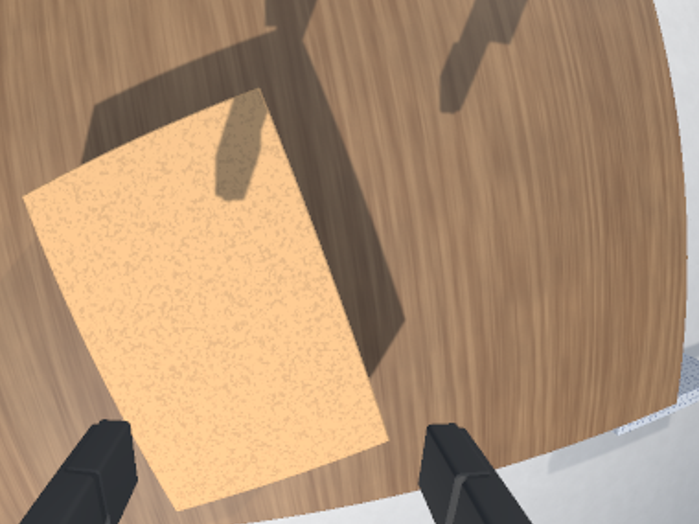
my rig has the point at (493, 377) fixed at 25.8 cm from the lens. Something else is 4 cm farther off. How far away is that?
29.8 cm

